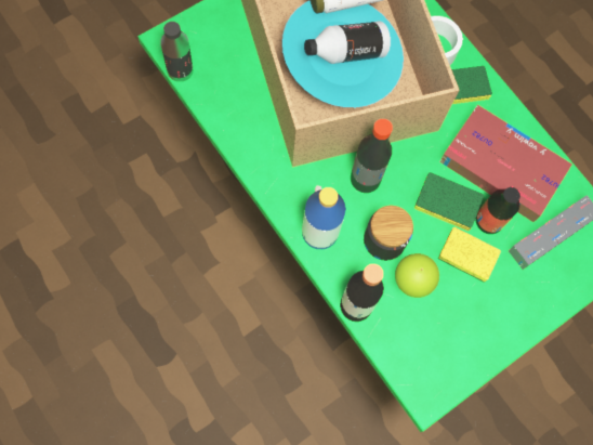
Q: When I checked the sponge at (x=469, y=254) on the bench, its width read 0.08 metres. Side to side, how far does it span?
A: Based on your figure, 0.08 metres.
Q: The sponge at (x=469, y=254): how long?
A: 0.12 metres.
